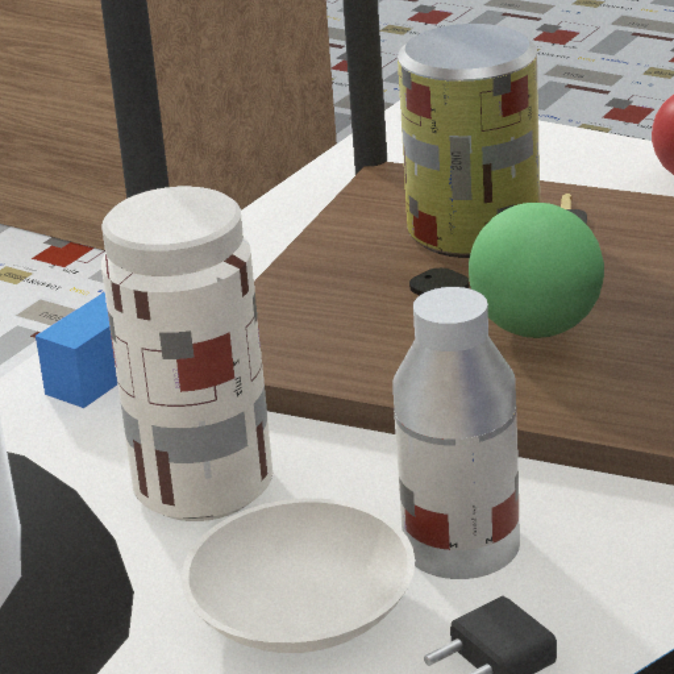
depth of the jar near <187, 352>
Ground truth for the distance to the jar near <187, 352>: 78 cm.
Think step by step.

Depth ≈ 78.0 cm (your figure)
So the depth is 78.0 cm.
